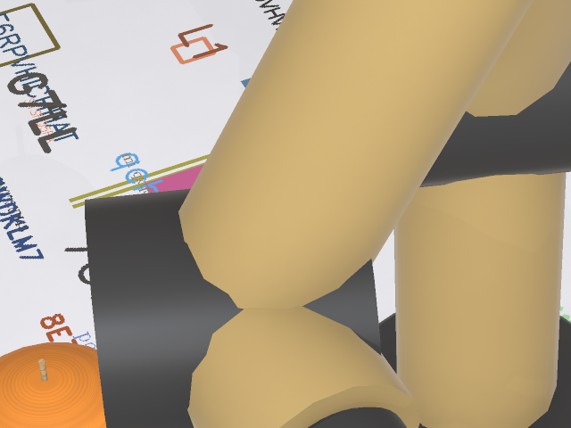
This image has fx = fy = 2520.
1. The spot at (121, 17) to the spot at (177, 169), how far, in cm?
About 11.9cm apart.
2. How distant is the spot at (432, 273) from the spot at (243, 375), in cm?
Just about 16.7cm.
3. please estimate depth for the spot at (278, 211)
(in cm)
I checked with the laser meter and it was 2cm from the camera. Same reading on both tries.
I think there's been a mix-up: it looks like 77.4cm, not 2cm.
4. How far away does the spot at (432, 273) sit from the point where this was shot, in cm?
Roughly 93.3cm.
